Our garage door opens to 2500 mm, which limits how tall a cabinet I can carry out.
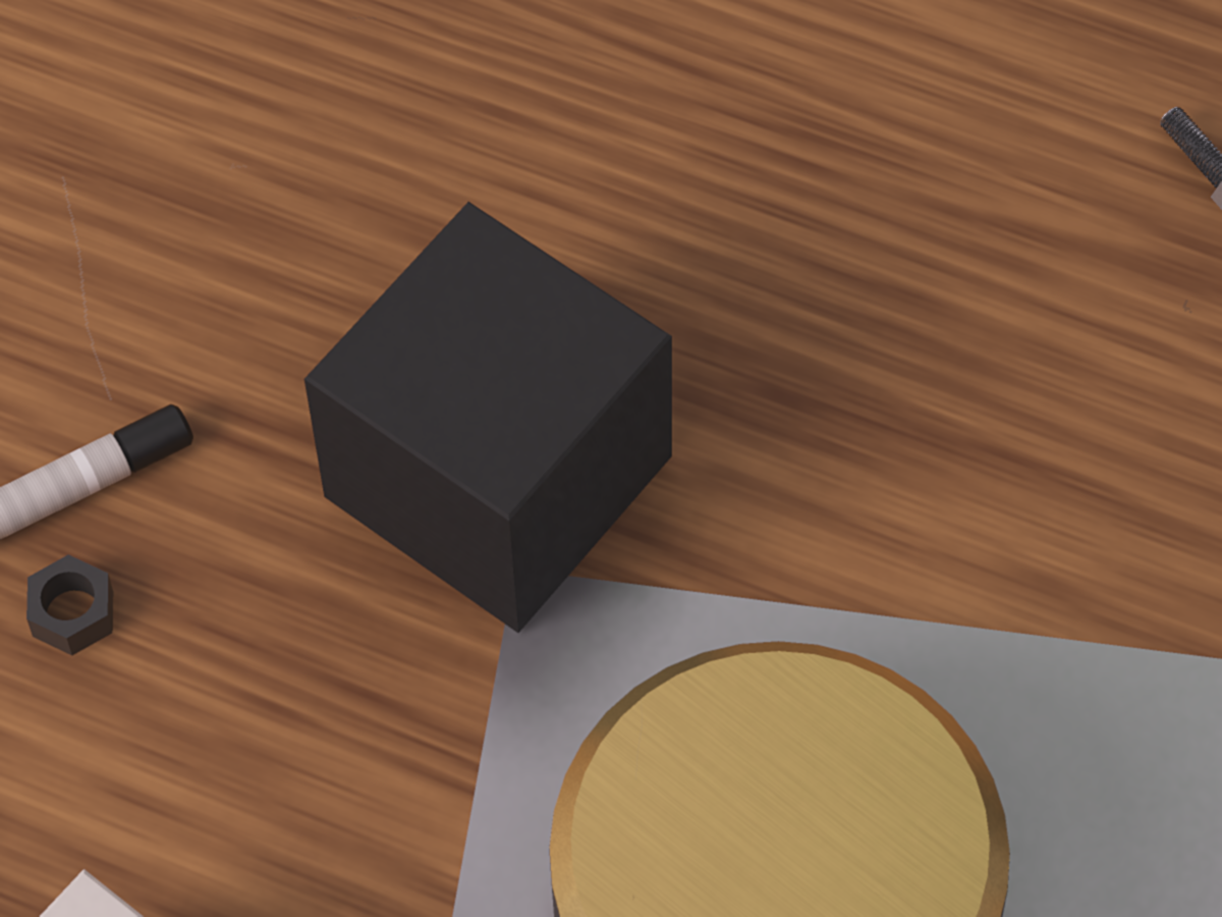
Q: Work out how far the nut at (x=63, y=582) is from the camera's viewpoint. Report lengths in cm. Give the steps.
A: True span ≈ 1.7 cm
Edge pixels: (26, 605), (112, 605)
Span in pixels = 112 − 26 = 86 px
Focal length ≈ 3920 px
Depth = focal length × true span ÷ span in pixels = 3920 × 1.7 ÷ 86 = 77.5 cm
